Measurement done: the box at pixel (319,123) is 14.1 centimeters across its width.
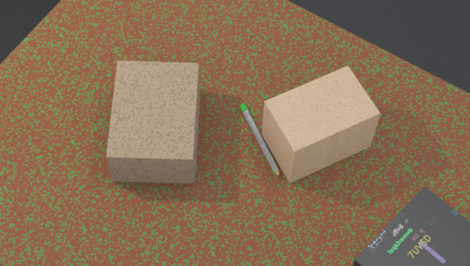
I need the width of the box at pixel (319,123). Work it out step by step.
Actual size ≈ 14.1 cm, as given
No estimate is needed, so the answer is 14.1 cm.
